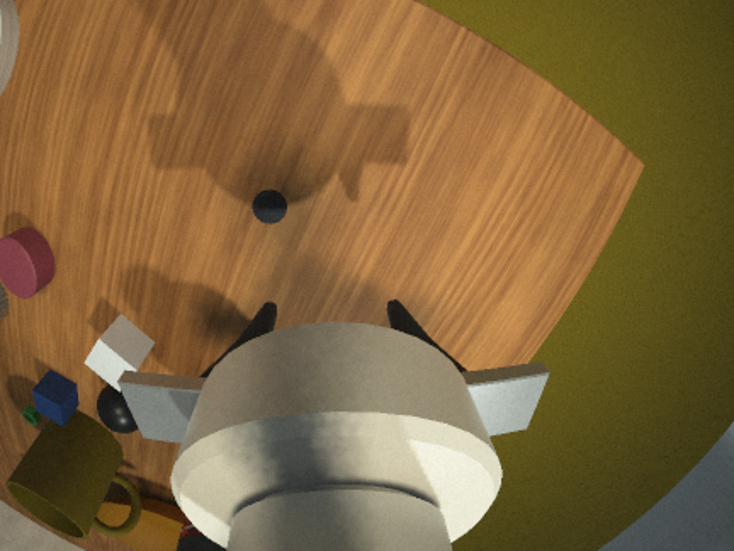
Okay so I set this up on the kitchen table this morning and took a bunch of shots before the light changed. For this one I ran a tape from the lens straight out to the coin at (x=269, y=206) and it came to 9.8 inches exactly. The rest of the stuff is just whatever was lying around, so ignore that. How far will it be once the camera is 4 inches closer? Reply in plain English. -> Going by the figure you gave, it's 5.8 inches.
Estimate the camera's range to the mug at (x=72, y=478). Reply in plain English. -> The distance from the camera to the mug at (x=72, y=478) is 10.4 inches.
